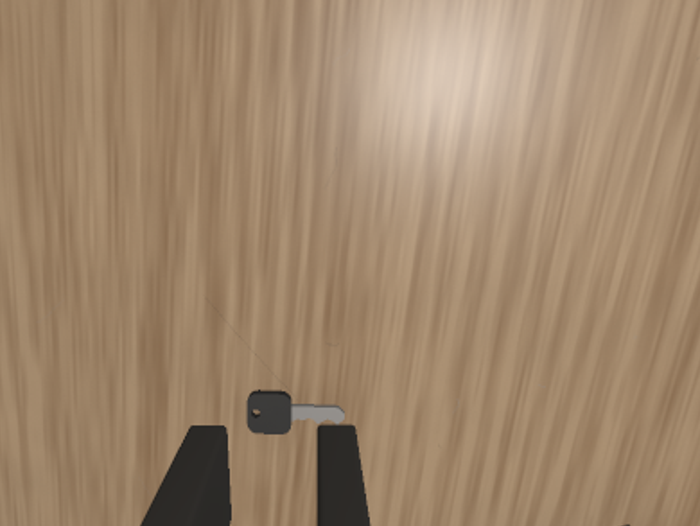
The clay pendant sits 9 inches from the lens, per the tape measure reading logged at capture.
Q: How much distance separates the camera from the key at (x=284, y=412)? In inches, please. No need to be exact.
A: Roughly 8 inches.
